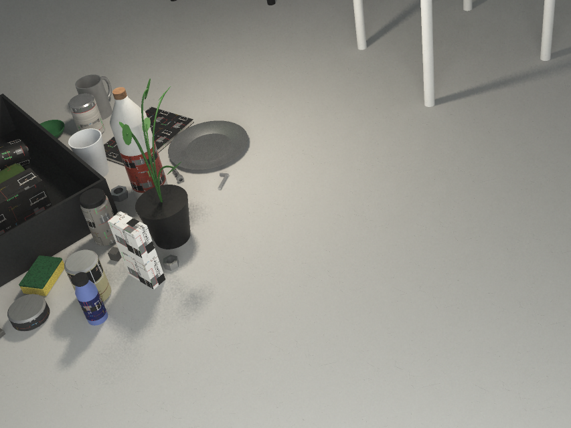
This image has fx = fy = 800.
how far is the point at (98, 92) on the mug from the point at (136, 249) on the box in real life 0.75m.
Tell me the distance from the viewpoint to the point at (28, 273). 1.84m.
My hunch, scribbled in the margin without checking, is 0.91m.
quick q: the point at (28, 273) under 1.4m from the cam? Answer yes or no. No.
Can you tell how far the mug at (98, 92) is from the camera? 2.29m.
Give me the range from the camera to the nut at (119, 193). 2.03m.
